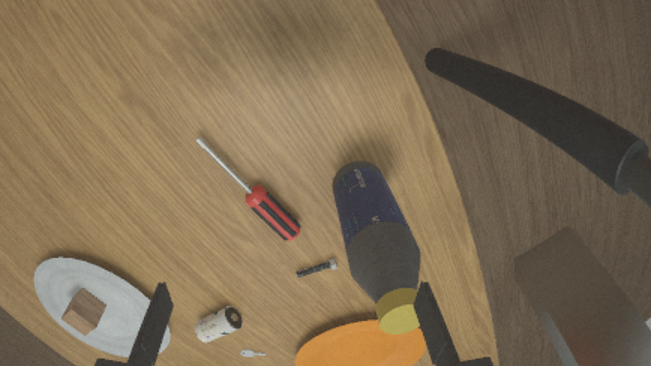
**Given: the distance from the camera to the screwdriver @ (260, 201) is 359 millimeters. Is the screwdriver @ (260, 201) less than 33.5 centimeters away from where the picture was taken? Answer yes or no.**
no

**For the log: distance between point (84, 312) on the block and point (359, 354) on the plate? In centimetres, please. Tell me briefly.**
It comes to 51.4 centimeters.

